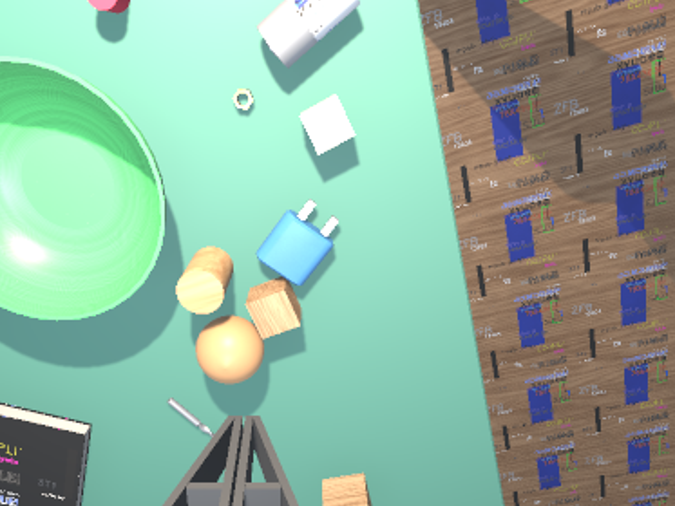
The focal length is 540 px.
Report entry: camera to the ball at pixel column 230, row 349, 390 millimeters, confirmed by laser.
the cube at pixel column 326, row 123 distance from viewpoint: 364 millimeters
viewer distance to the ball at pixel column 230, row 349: 390 millimeters
